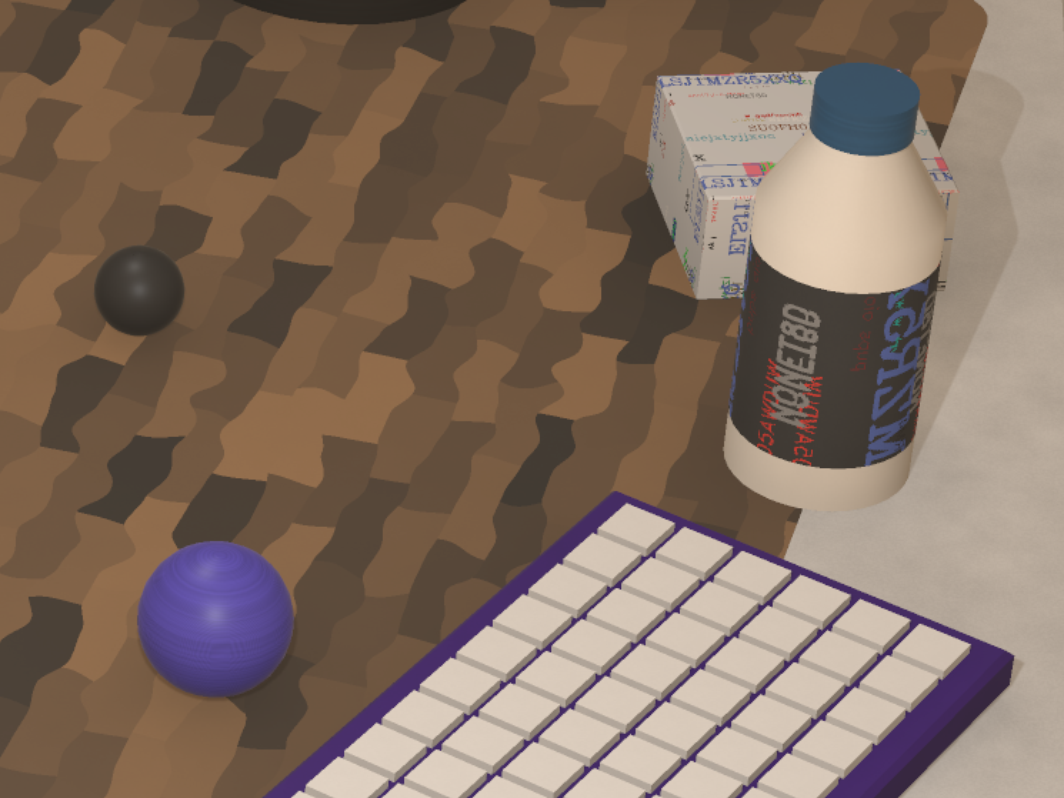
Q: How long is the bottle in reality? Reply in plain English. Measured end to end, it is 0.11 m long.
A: The stated value is 0.11 m.
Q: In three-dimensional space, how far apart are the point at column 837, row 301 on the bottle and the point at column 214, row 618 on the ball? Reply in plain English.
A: I get 0.18 m.
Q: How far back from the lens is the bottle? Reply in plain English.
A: The camera is 1.38 m from the bottle.
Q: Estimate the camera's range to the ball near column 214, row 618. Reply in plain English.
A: That's 1.31 m.
